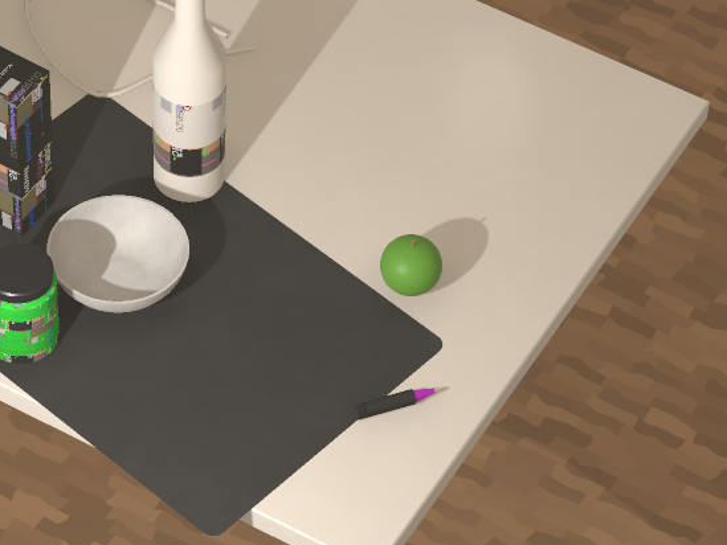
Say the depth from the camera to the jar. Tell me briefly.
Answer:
Approximately 3.44 m.
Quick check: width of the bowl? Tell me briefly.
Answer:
roughly 0.14 m
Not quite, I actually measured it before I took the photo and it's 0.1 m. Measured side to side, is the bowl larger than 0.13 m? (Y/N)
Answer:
N
